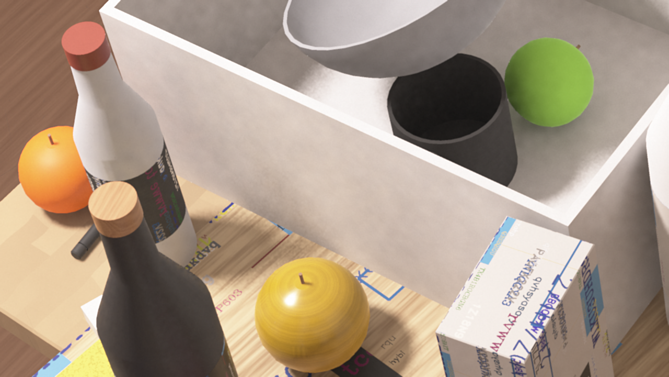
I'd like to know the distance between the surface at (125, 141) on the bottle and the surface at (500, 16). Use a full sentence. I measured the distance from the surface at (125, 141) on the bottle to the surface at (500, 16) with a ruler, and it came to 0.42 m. The surface at (125, 141) on the bottle and the surface at (500, 16) are 0.42 m apart.
